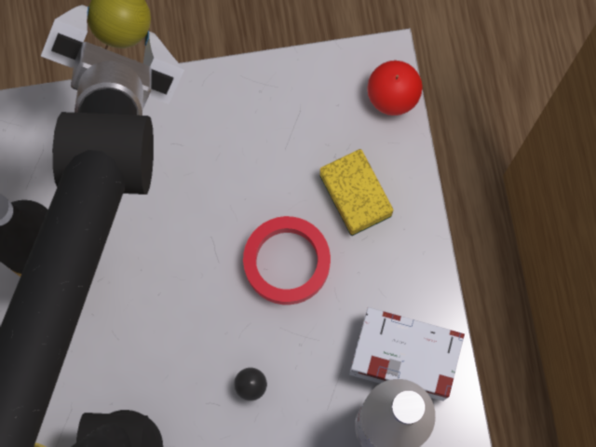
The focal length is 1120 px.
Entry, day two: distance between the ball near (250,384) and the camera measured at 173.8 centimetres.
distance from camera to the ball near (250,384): 173.8 centimetres.
